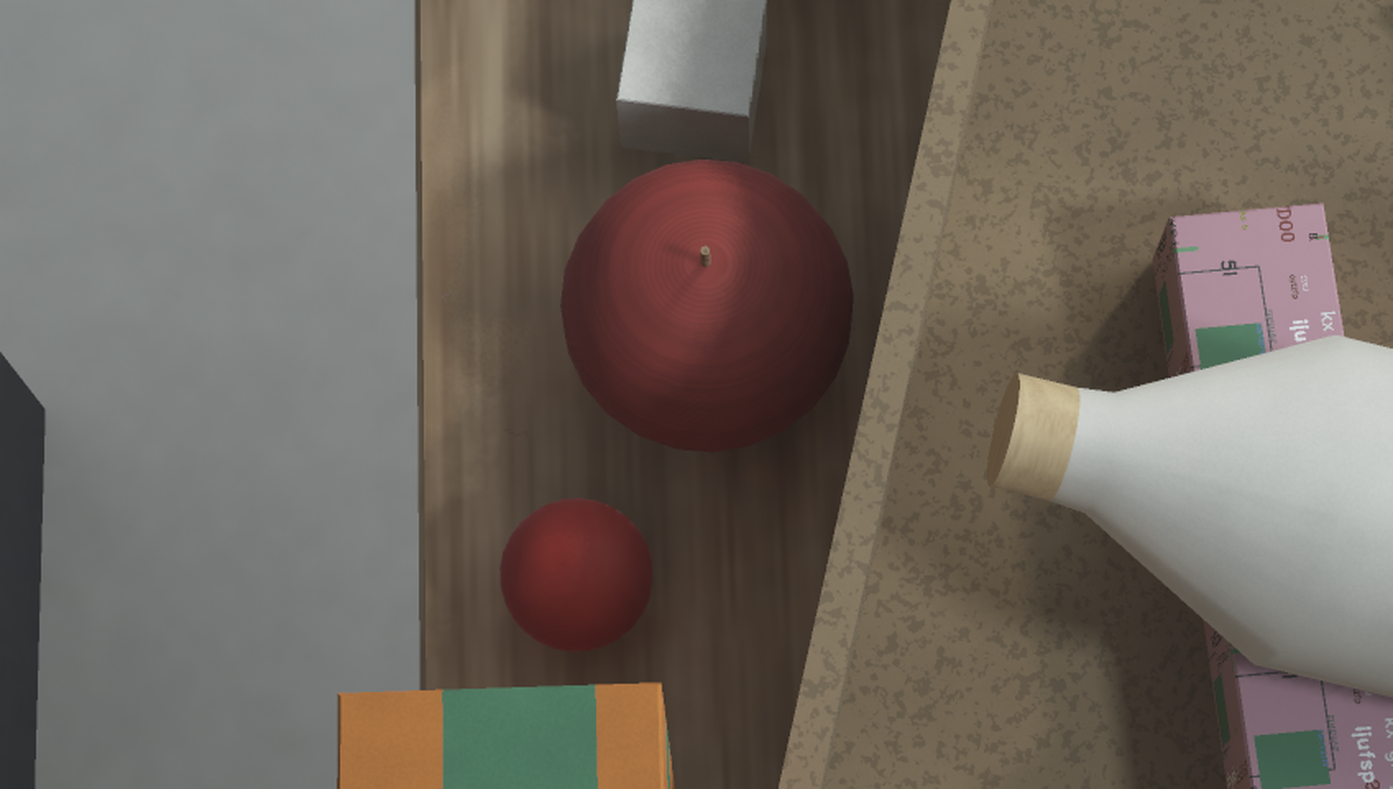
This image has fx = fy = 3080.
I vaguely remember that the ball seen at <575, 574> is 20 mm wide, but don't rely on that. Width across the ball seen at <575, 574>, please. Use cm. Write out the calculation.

Depth ≈ 85.0 cm
Opposite edges: (500, 574), (651, 574)
Size in pixels = 651 - 500 = 151 px
Real size = depth * size in pixels / focal length = 85.0 * 151 / 3080 = 4.2 cm
